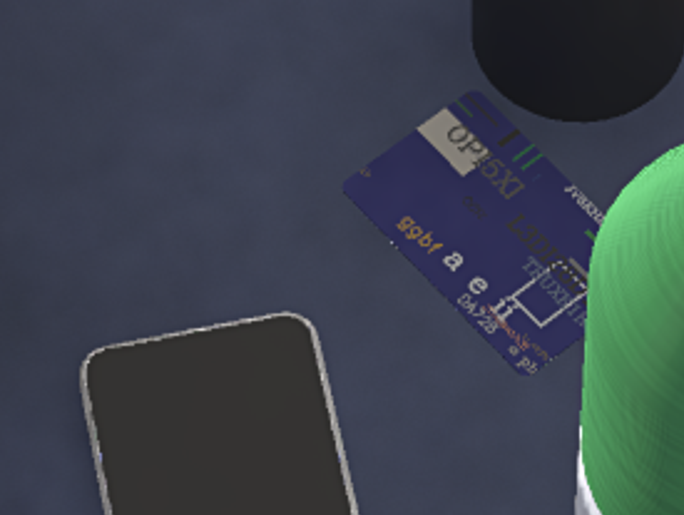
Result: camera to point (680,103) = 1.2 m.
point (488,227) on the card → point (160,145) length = 0.103 m.
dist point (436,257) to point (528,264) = 0.027 m.
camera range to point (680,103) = 1.2 m.
